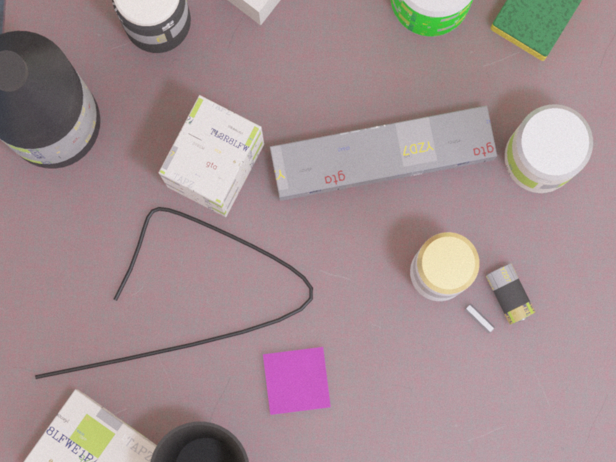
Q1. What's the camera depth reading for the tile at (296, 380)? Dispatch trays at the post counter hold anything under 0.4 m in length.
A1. 1.98 m

